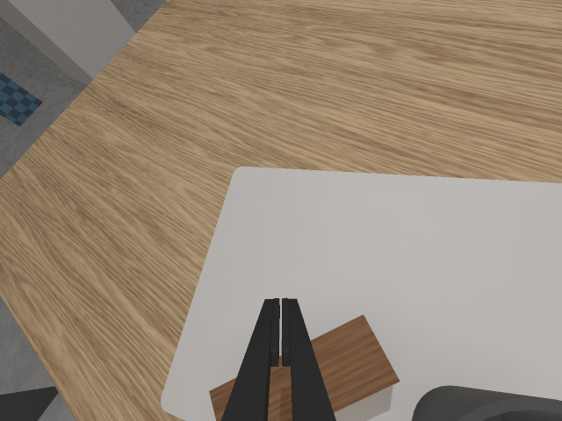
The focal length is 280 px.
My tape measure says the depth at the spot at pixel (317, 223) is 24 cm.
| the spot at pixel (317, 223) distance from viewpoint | 24 cm |
